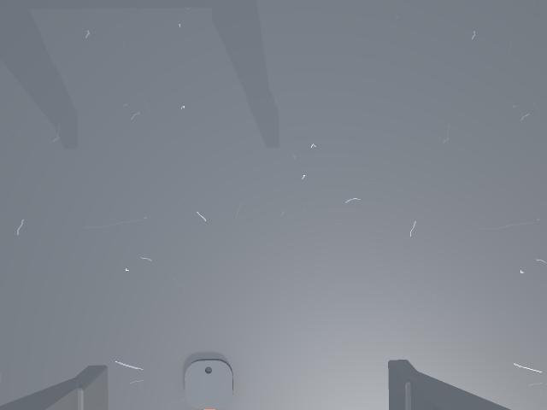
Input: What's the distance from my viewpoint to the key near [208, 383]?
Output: Its depth is about 0.243 m.
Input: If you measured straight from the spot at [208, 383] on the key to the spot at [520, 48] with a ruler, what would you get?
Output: It comes to 0.272 m.
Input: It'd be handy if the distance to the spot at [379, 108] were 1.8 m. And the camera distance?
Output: 0.252 m from the camera.
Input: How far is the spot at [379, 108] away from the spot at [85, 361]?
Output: 0.23 m
